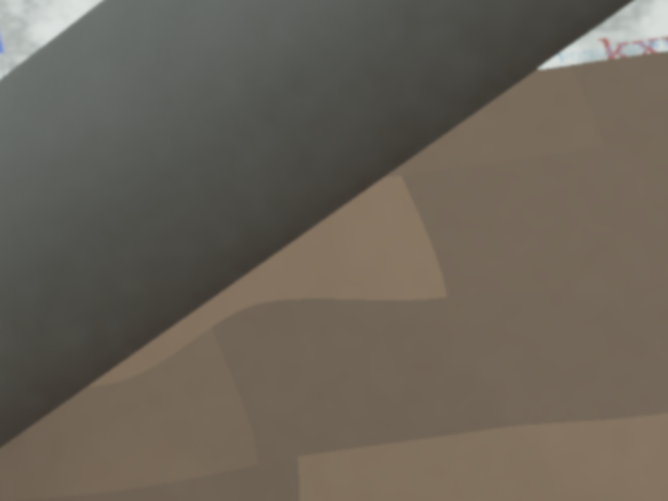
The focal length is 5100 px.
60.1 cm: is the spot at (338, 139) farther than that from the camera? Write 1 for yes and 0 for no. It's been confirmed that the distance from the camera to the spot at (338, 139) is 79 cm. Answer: 1
